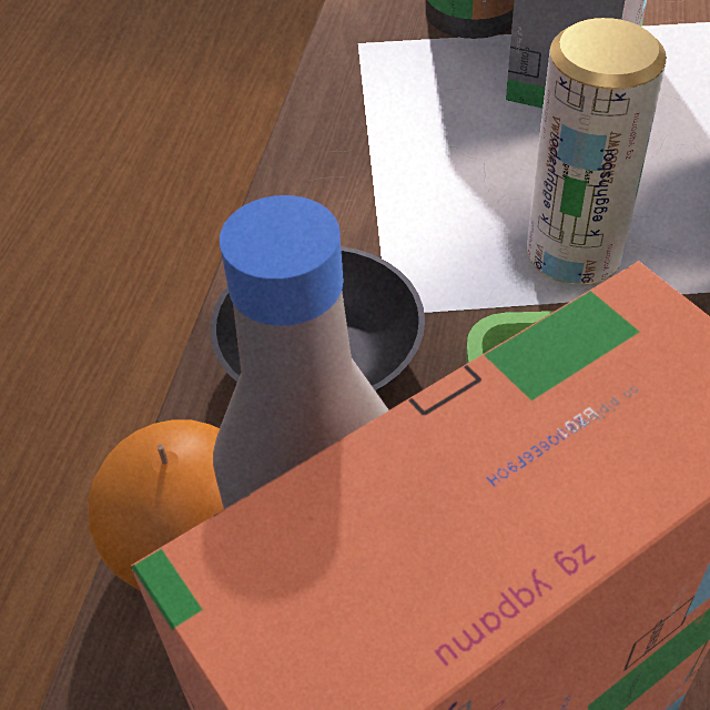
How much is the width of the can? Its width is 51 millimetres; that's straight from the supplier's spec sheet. 51 millimetres
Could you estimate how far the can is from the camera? 487 millimetres
